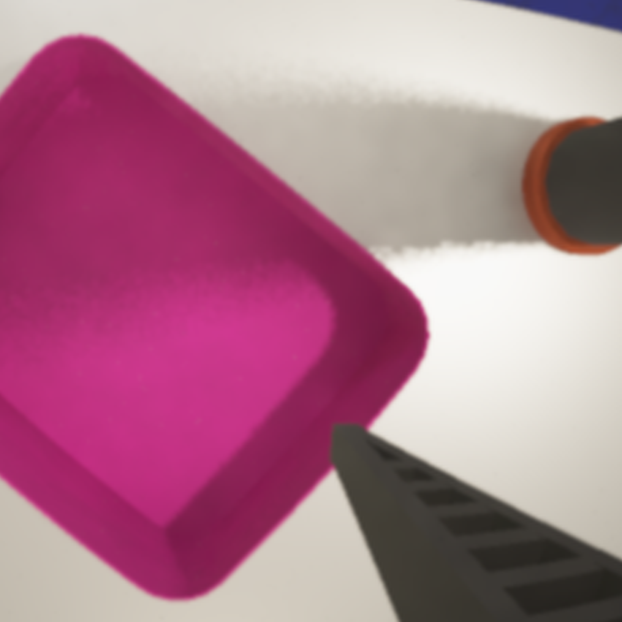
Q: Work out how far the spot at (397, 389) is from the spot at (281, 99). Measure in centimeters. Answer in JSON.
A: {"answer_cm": 19}
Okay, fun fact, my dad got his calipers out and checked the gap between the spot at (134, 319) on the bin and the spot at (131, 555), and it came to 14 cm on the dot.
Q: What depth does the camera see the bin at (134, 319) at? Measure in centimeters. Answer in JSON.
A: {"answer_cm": 41}
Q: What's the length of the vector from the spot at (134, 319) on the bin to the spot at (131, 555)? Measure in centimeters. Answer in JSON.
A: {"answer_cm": 14}
